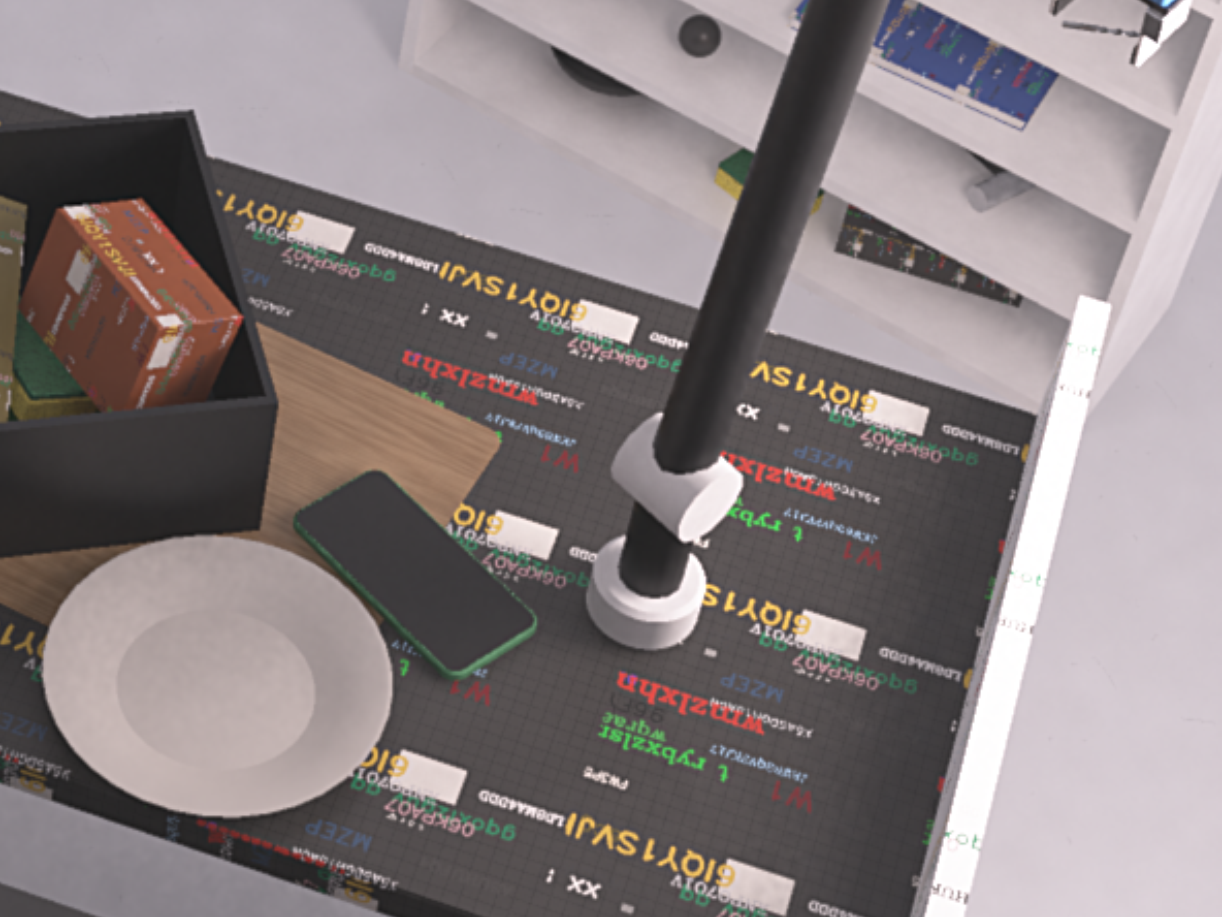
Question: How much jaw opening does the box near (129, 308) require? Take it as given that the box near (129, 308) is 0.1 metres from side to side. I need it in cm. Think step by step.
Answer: Real span = 10.0 cm (your figure)
So the width is 10.0 cm.
